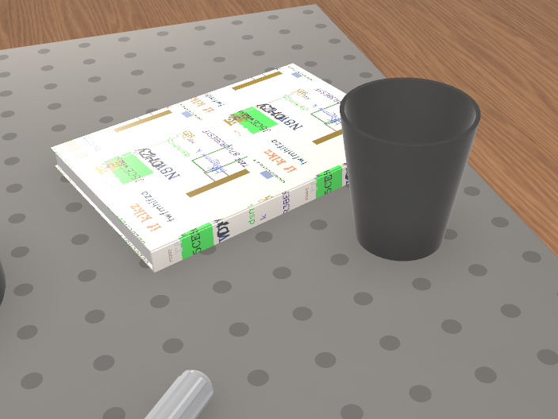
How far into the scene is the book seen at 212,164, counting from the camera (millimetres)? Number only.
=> 586
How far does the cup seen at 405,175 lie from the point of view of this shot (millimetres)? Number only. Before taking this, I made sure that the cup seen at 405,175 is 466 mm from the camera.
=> 466
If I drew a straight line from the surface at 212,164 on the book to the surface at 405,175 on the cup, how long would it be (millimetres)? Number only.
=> 175
